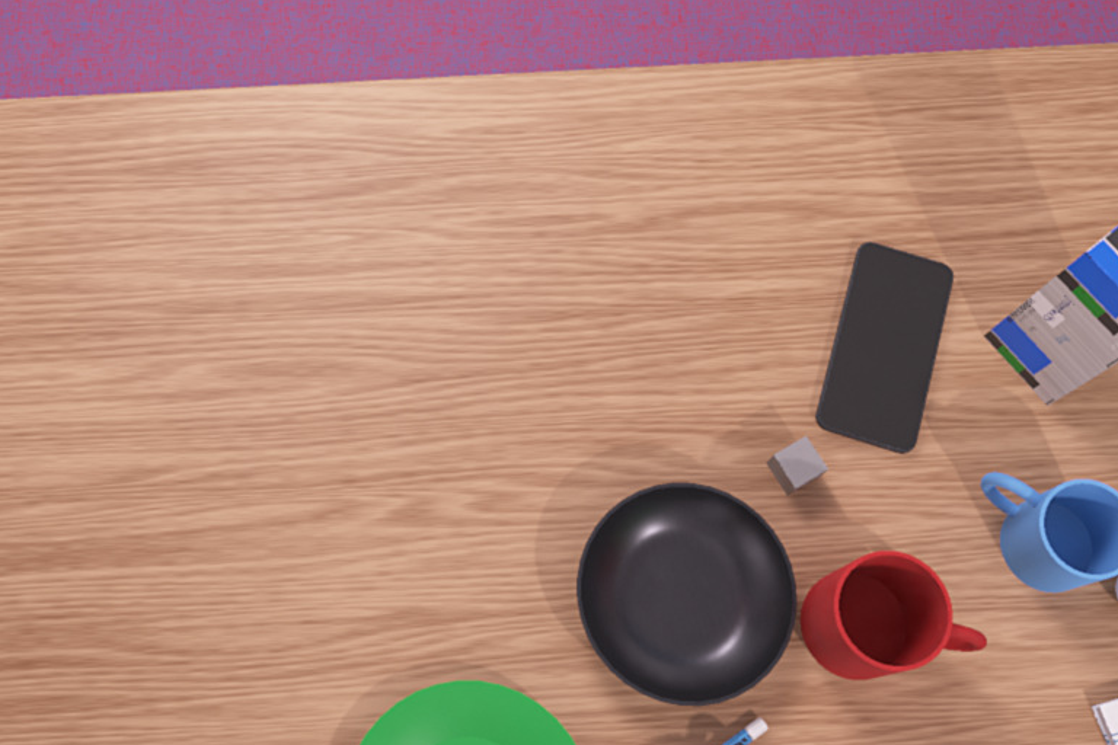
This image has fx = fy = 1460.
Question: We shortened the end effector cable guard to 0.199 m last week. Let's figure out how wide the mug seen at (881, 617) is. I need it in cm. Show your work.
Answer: Distance from the camera ≈ 102.4 cm
Endpoints: (802, 636), (948, 595)
Size in pixels = √((948 - 802)² + (636 - 595)²) = 152 px
Actual size = distance from the camera × size in pixels / focal length = 102.4 × 152 / 1460 = 10.7 cm
